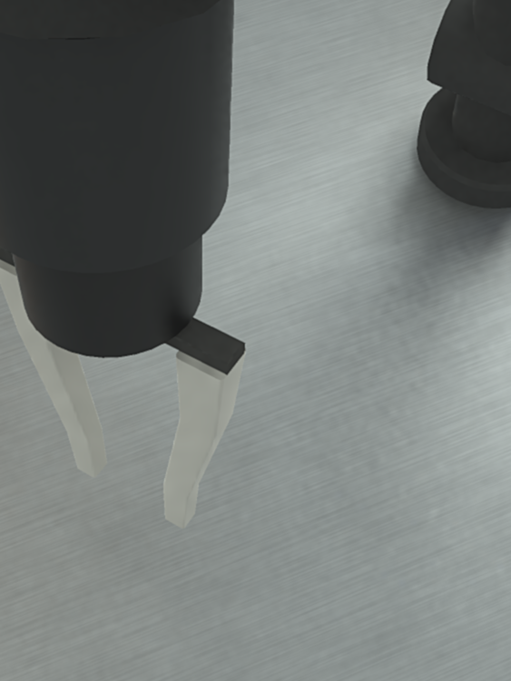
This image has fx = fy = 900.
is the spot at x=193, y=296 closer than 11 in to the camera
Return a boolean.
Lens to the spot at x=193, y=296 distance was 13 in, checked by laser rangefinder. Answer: false
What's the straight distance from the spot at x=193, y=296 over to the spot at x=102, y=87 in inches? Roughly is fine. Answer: about 5 in
